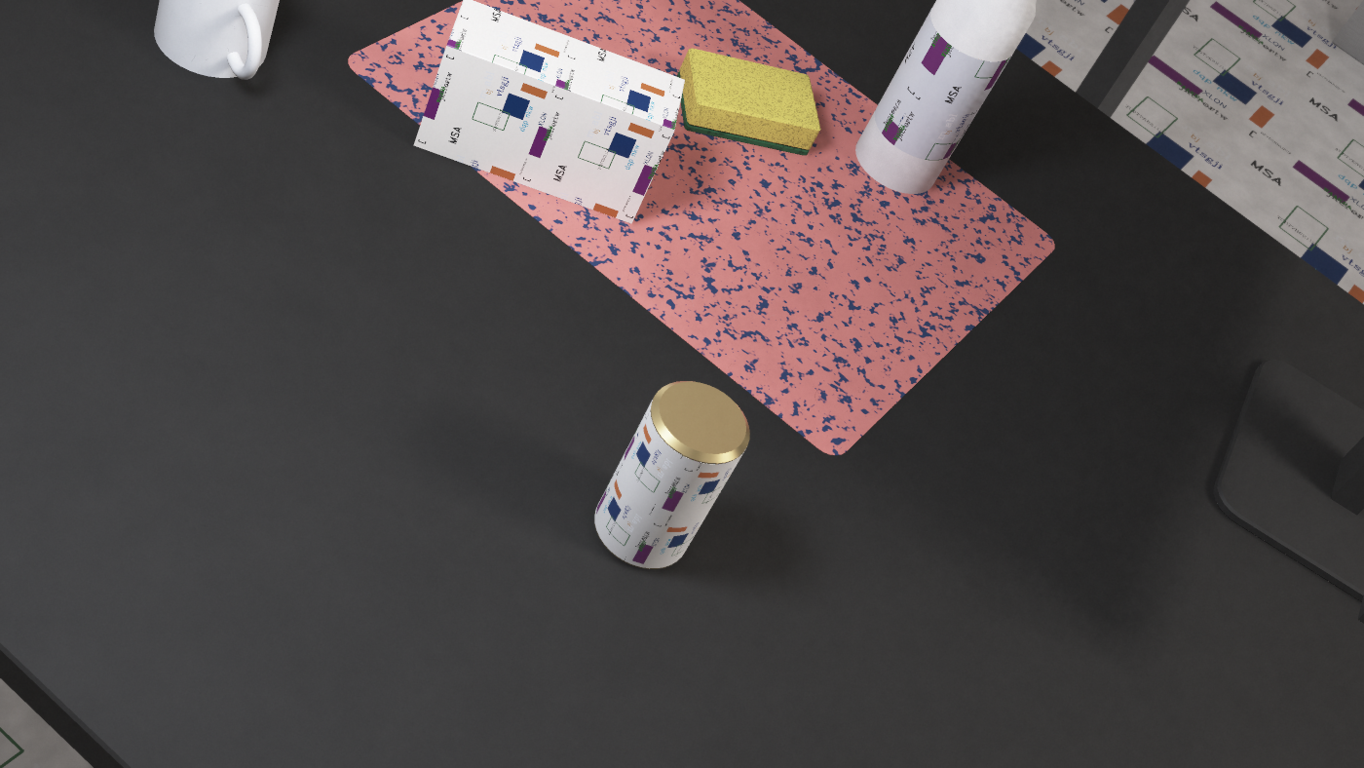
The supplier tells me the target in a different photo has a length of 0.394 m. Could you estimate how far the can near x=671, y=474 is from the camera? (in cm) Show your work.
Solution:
Physical span ≈ 13.2 cm
Edges: (626, 562), (717, 389)
Apparent span = √((717 − 626)² + (562 − 389)²) = 195 px
Focal length ≈ 1830 px
Distance = focal length × physical span / apparent span = 1830 × 13.2 / 195 = 123.9 cm
